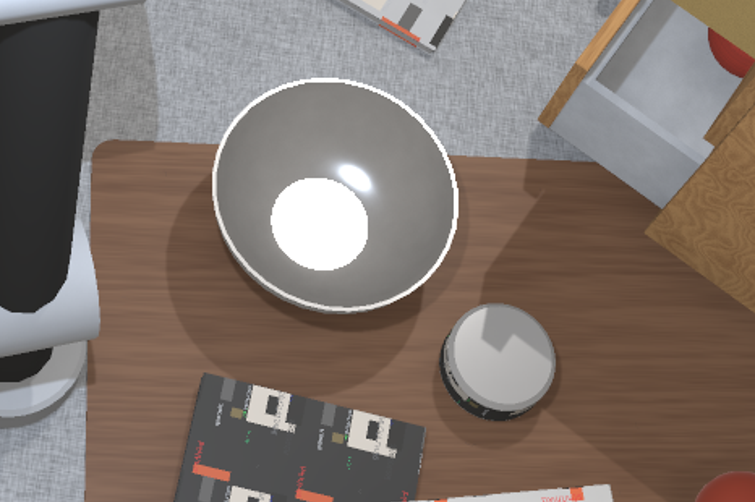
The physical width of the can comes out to 0.09 m.
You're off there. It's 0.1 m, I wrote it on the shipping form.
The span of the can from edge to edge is 0.1 m.
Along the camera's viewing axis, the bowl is 1.82 m out.
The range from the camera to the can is 1.73 m.
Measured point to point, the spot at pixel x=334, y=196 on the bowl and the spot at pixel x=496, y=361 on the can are 0.21 m apart.
